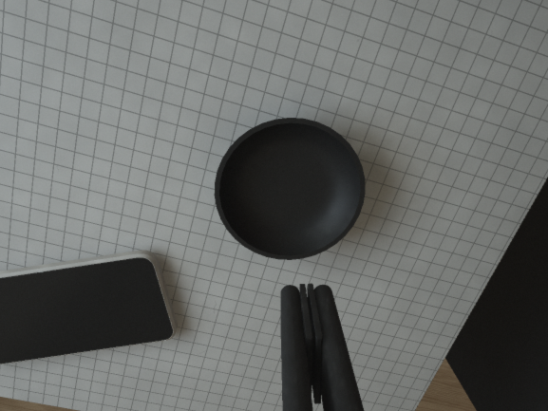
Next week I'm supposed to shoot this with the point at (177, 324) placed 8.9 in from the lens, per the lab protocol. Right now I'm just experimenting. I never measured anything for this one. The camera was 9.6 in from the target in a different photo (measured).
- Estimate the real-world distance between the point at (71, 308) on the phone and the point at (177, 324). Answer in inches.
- about 2.8 in
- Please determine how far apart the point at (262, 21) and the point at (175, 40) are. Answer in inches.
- about 1.9 in
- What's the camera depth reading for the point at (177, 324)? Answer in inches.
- about 11.2 in
